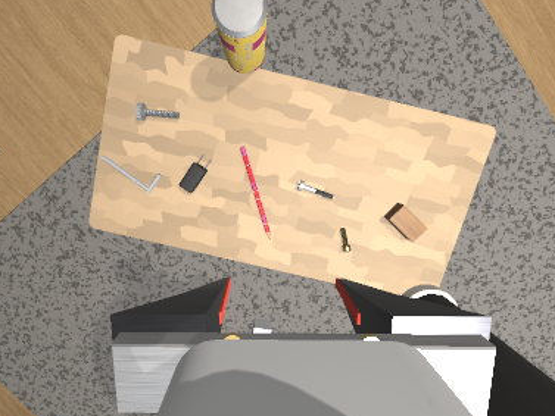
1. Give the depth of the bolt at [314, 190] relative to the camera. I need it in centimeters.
42.6 cm.
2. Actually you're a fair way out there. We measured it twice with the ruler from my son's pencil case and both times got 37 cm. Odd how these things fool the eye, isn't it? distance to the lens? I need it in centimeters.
37 cm.
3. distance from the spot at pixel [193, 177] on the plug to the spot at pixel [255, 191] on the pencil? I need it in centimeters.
7.9 cm.
